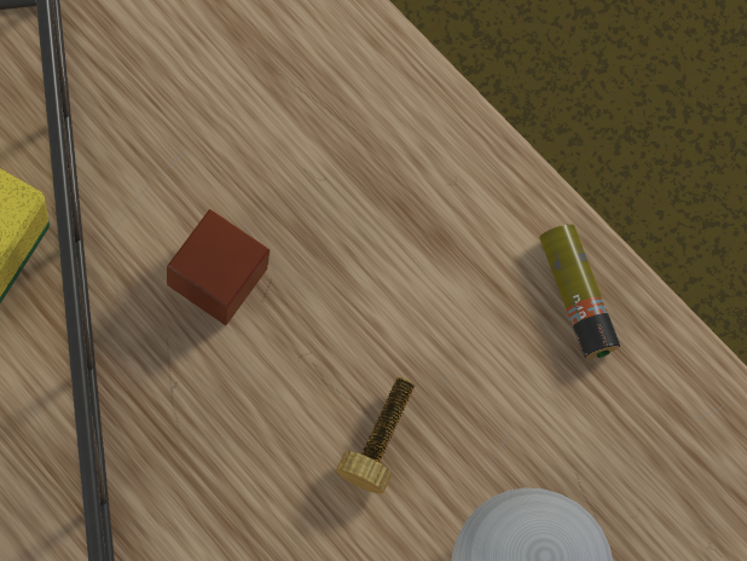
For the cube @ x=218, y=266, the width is 3 centimeters.
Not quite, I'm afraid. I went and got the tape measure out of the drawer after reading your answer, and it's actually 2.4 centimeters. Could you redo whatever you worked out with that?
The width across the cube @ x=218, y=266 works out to 2.4 centimeters.
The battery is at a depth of 63.8 centimeters.
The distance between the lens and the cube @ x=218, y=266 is 63.1 centimeters.
